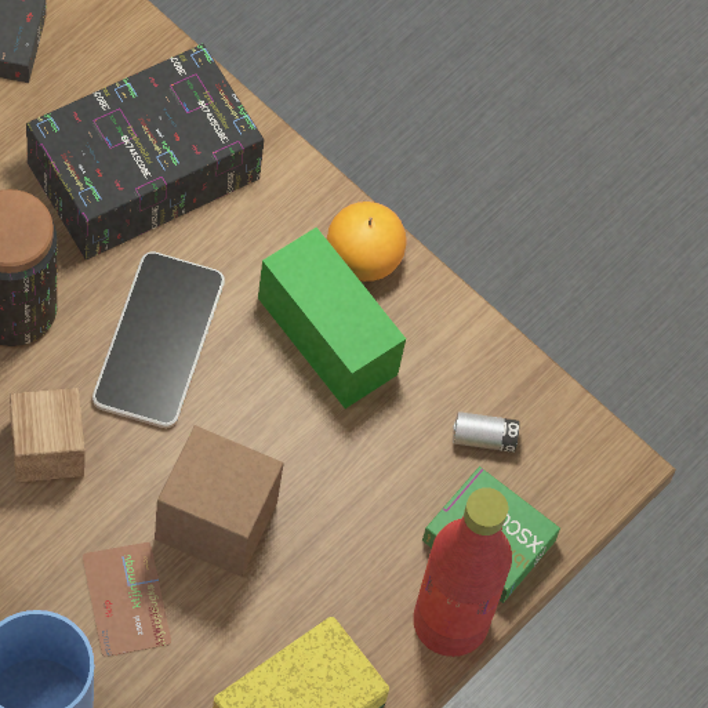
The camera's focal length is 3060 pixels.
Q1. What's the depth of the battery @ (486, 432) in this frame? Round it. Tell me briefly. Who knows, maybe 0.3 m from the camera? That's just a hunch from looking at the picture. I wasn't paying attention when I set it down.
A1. Its depth is about 2.4 m.

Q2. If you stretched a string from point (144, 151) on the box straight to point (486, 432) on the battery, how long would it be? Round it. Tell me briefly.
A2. Somewhere around 0.4 m.

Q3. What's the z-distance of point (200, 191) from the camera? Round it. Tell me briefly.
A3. That's 2.5 m.

